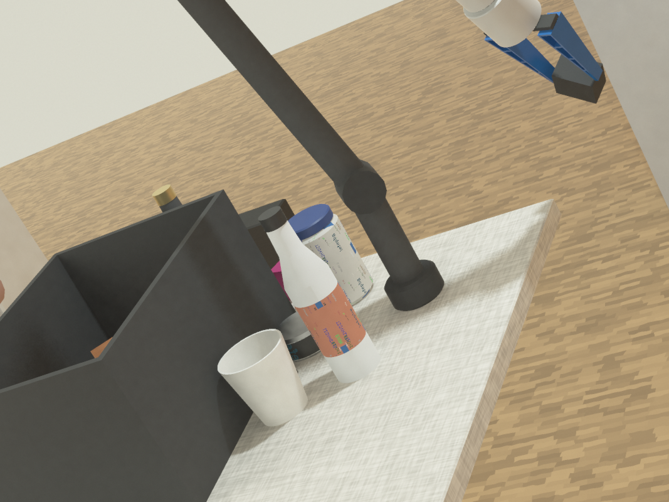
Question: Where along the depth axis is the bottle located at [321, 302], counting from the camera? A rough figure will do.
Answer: About 160 cm.

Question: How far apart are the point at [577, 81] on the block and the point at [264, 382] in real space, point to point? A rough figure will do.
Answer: About 54 cm.

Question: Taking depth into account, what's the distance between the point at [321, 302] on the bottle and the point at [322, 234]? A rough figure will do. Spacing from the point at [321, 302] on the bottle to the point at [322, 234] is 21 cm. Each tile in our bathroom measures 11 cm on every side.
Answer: 21 cm.

